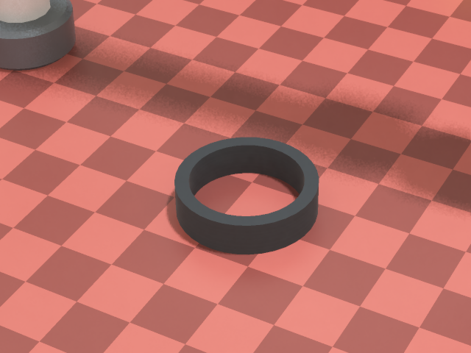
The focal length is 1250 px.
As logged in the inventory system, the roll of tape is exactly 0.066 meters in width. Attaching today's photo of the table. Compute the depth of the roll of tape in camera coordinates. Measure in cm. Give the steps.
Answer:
Actual size ≈ 6.6 cm (given)
Endpoints: (175, 195), (318, 195)
Apparent size = 318 − 175 = 143 px
Depth = focal length × actual size ÷ apparent size = 1250 × 6.6 ÷ 143 = 57.7 cm
